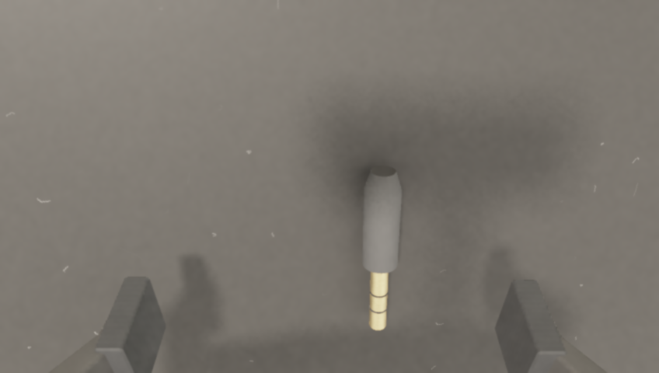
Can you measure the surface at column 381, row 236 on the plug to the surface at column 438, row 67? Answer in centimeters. 5.6 centimetres
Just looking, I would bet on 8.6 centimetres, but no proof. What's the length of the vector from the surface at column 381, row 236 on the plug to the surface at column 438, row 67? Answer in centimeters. 5.6 centimetres
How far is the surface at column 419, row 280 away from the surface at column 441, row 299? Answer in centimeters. 1.5 centimetres
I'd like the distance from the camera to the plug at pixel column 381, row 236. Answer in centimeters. 16.1 centimetres
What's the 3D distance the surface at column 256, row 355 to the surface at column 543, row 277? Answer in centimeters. 12 centimetres
